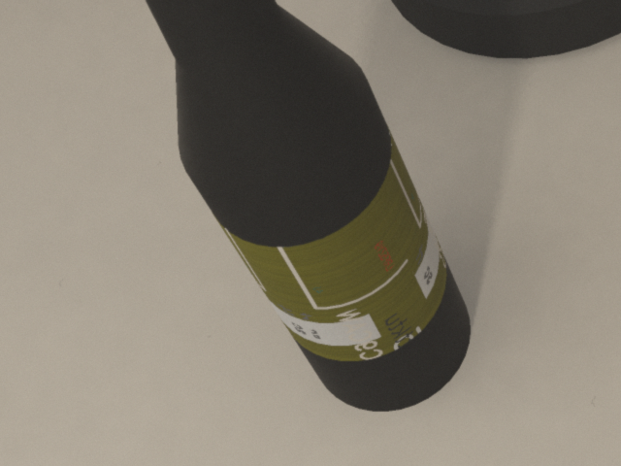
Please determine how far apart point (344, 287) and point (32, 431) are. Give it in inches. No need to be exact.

7

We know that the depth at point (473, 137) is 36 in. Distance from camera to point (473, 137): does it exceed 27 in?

Yes.

